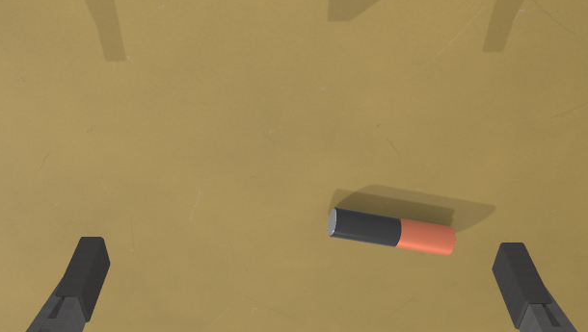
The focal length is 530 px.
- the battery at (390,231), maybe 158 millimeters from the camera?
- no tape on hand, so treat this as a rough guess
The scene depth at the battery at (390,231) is 185 millimeters.
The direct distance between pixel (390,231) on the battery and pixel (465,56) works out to 65 millimeters.
